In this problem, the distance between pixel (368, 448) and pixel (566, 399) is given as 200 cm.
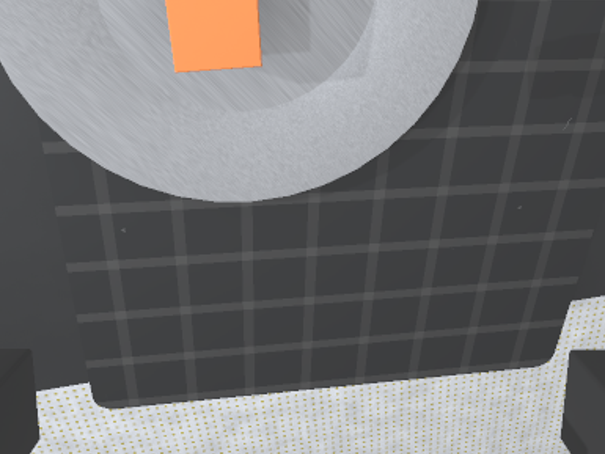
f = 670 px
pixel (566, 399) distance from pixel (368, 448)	200 cm
